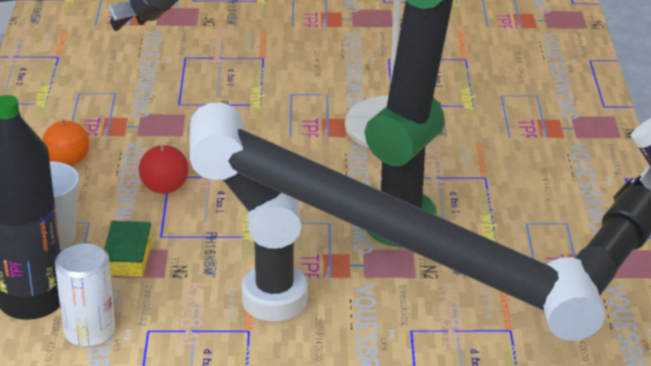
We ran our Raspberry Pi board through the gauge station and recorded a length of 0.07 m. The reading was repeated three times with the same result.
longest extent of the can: 0.13 m
